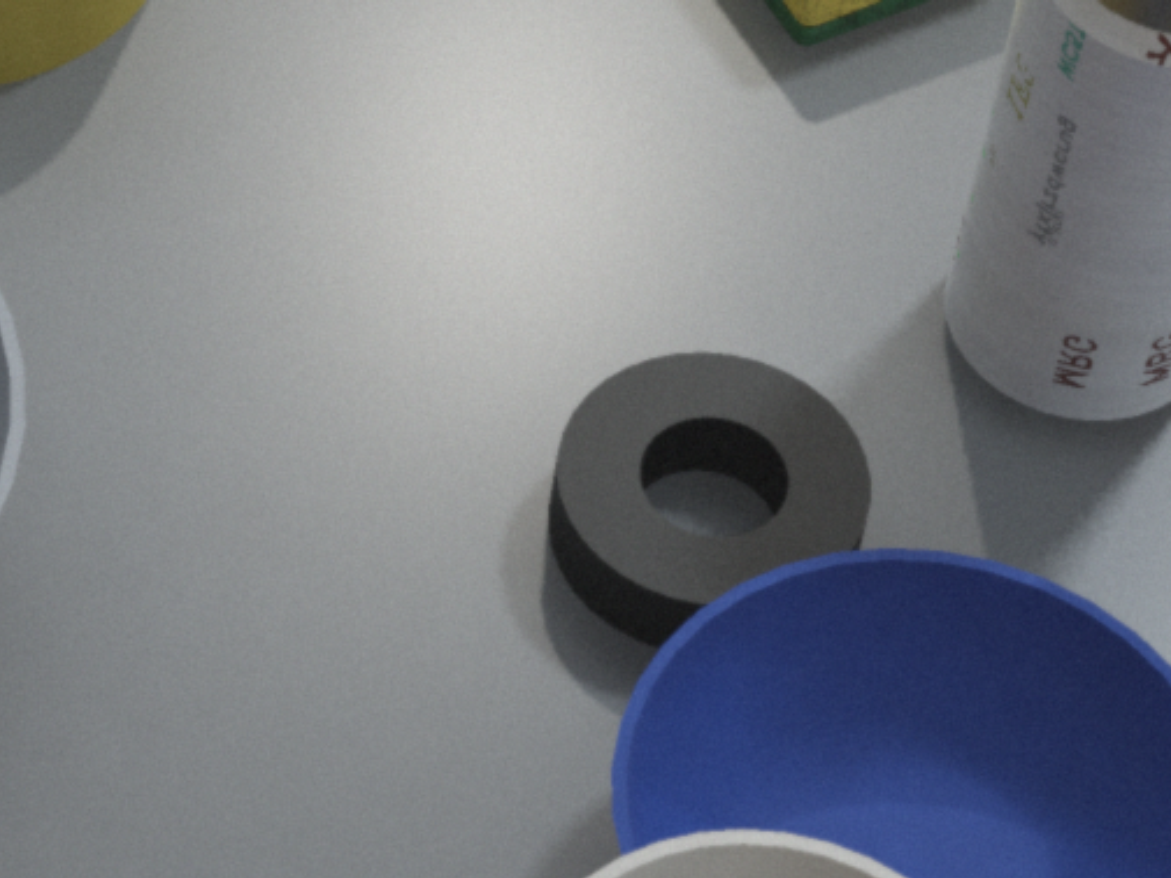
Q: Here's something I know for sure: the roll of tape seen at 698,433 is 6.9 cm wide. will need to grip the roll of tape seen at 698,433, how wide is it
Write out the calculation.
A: True size = 6.9 cm (from the question)
There's nothing to calculate: the width is 6.9 cm.
